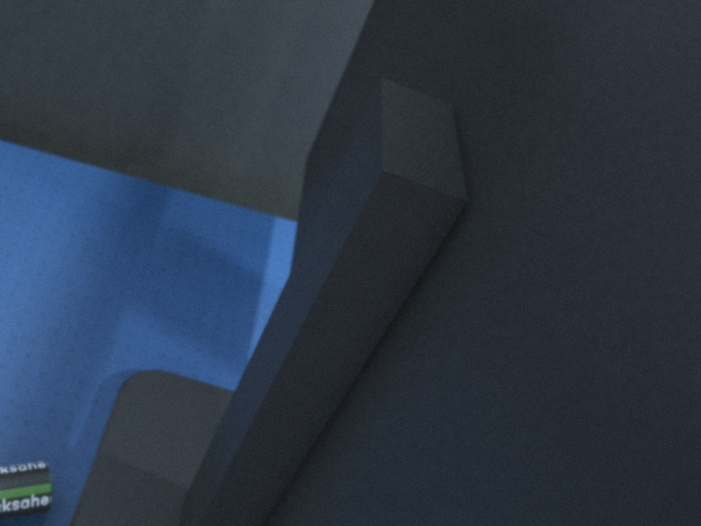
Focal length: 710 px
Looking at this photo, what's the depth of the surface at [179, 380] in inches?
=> 18
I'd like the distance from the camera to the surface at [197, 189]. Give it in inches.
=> 26
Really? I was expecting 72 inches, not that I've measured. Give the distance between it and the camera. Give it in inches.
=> 26
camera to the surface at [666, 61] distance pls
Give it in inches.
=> 5
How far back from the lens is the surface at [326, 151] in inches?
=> 19
